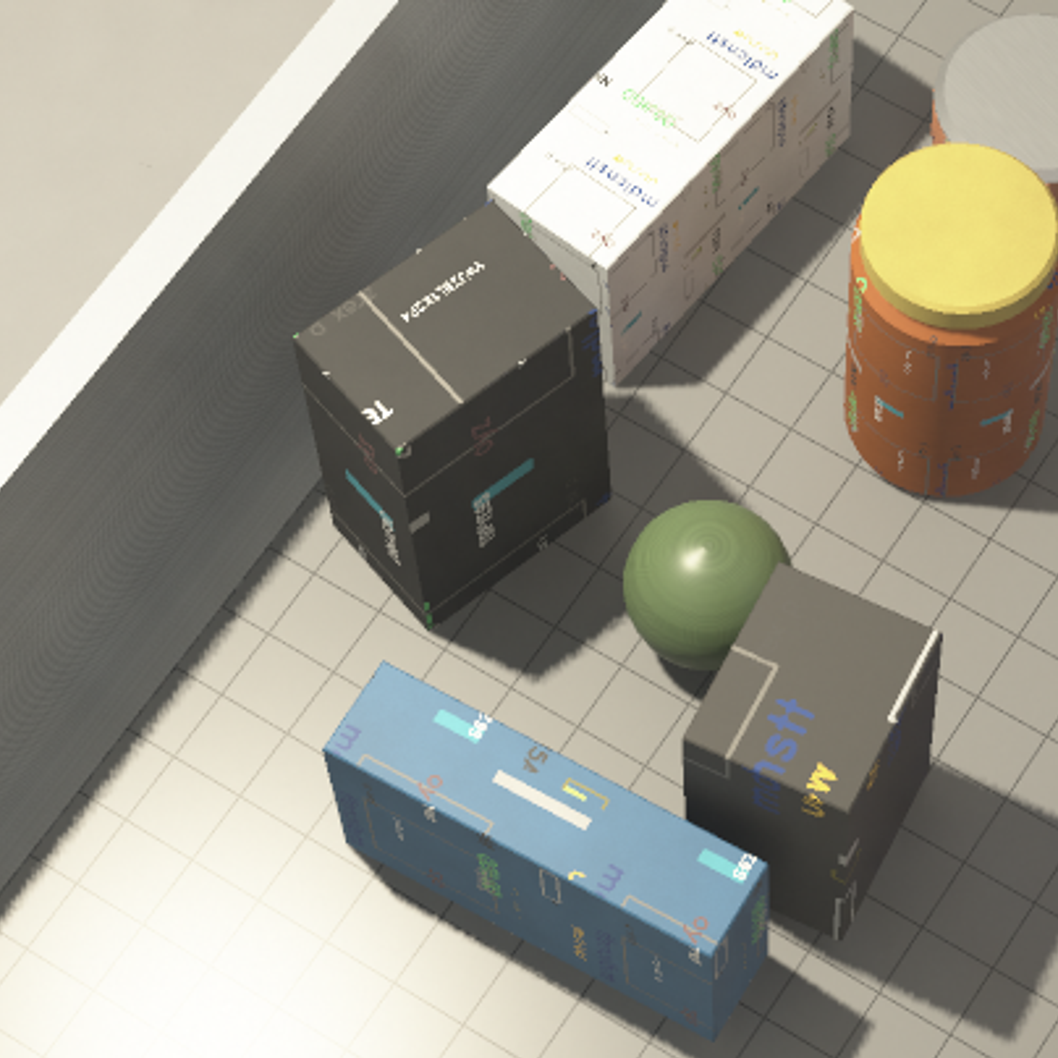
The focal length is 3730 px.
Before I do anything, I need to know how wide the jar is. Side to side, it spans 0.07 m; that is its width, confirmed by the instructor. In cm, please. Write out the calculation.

True size = 7.0 cm, as given
No estimate is needed, so the answer is 7.0 cm.
